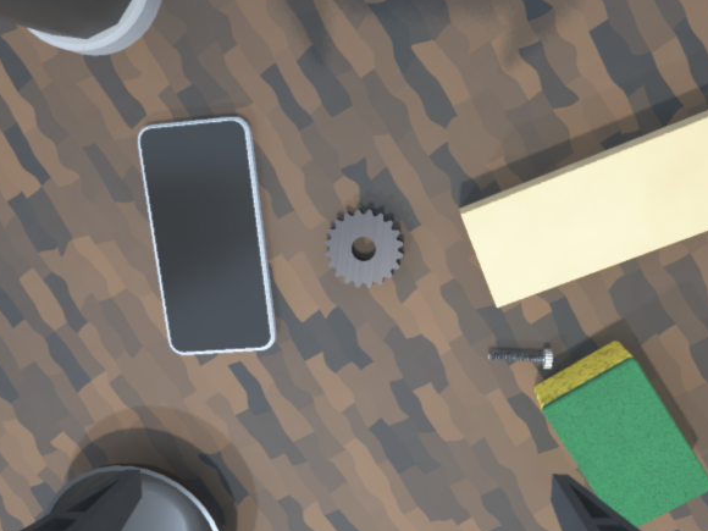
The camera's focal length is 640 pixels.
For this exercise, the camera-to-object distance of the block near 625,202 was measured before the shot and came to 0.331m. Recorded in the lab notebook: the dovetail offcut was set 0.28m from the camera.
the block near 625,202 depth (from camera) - 0.331m
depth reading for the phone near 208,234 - 0.396m
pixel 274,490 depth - 0.428m
